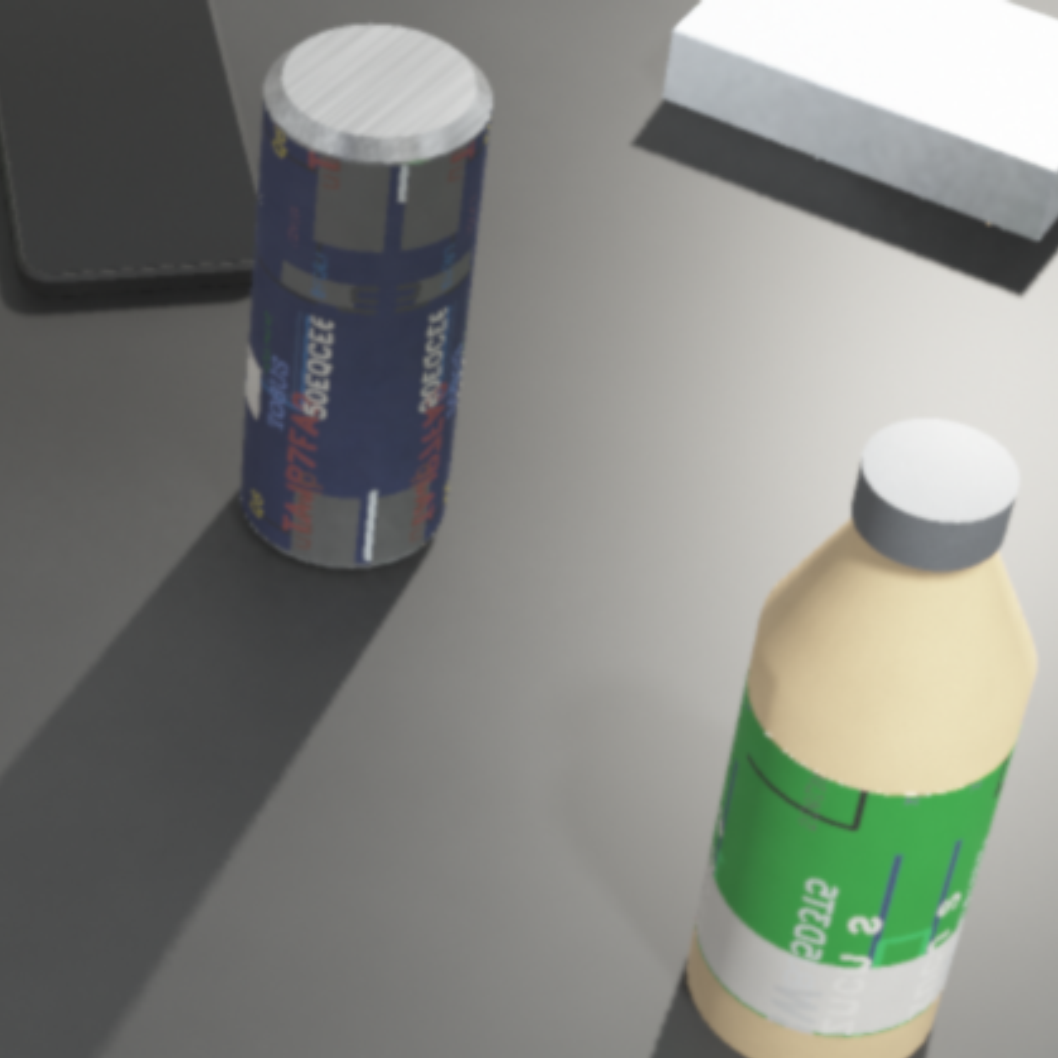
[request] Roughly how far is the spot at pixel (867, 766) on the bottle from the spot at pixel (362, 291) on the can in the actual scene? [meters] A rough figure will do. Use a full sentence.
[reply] A straight line from the spot at pixel (867, 766) on the bottle to the spot at pixel (362, 291) on the can would be 0.18 m long.
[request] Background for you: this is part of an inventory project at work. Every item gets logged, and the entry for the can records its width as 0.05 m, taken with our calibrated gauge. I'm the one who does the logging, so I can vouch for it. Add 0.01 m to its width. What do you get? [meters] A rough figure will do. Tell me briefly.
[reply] That comes to 0.06 m.
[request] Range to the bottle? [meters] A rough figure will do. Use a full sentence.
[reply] Along the camera's viewing axis, the bottle is 0.65 m out.
